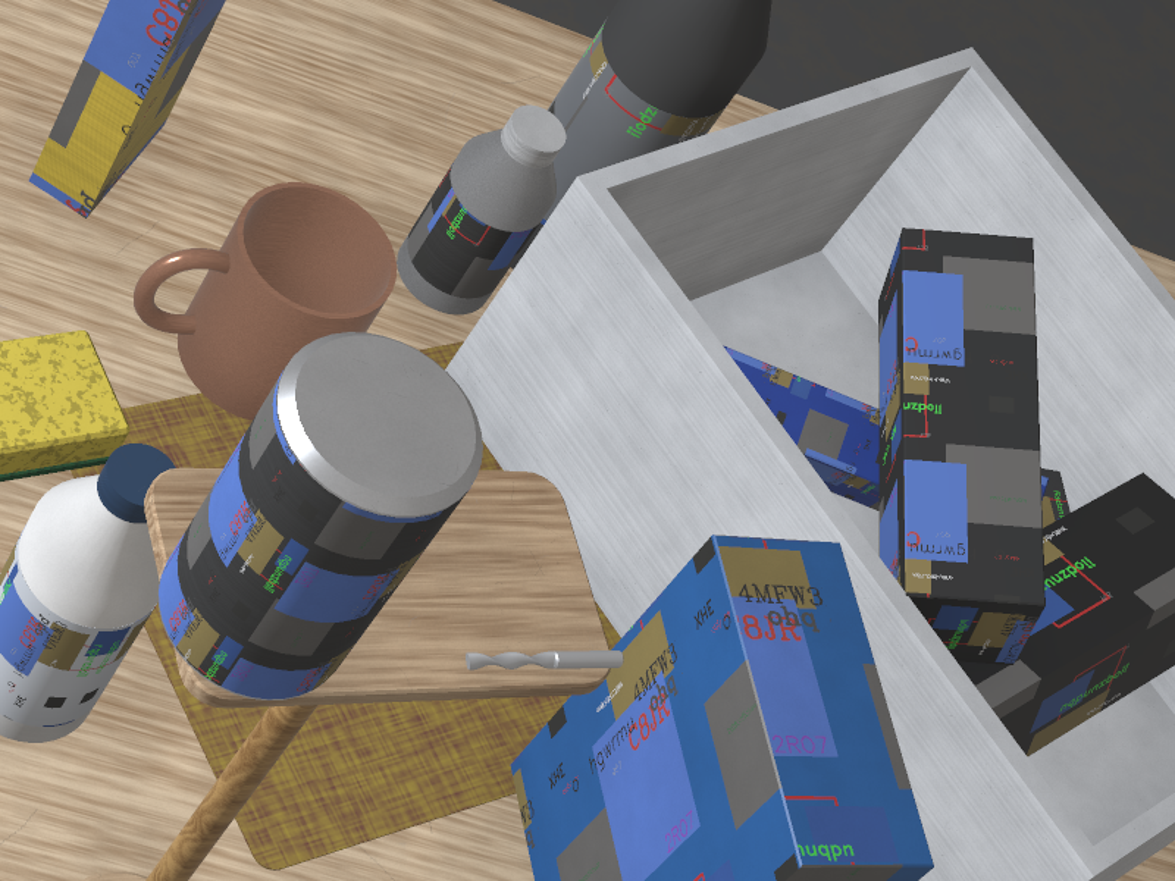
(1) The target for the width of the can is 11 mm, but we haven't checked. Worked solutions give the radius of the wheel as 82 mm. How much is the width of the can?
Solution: 64 mm
